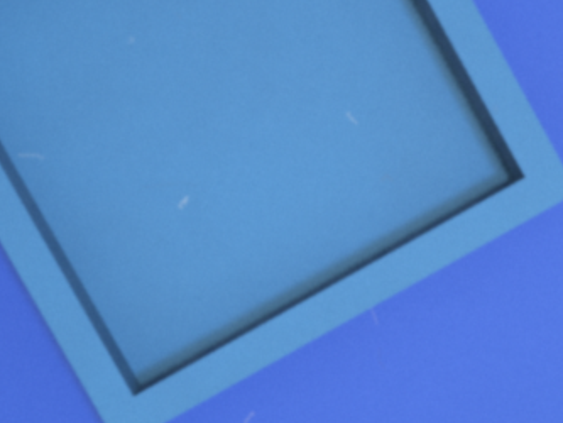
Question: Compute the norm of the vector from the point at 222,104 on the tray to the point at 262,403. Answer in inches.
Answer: Straight line: 2.4 in.

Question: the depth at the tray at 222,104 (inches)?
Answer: About 8.4 in from the camera.

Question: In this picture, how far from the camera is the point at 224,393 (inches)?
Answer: Estimated at 8.6 in.

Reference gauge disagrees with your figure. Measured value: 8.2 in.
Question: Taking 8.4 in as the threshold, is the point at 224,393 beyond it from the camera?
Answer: Nope.

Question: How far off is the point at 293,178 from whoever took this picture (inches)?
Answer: Depth: 8 in.

